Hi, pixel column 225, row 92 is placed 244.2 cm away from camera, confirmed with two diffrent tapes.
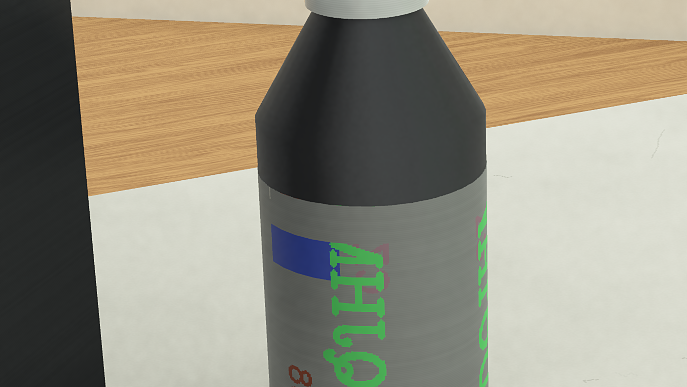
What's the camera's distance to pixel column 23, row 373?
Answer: Measured from the camera, pixel column 23, row 373 is 35.6 cm away.
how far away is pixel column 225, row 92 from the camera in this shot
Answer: Pixel column 225, row 92 has a depth from the camera of 244.2 cm.
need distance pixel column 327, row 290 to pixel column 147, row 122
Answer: Taking depth into account, pixel column 327, row 290 and pixel column 147, row 122 are 197.8 cm apart.
